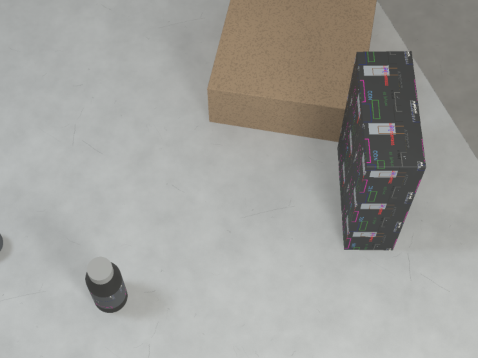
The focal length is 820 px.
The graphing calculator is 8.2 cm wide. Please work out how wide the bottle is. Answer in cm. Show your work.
Depth ≈ 97.6 cm
Edges: (90, 291), (122, 277)
Span in pixels = √((122 − 90)² + (291 − 277)²) = 35 px
Real span = depth × span in pixels ÷ focal length = 97.6 × 35 ÷ 820 = 4.2 cm
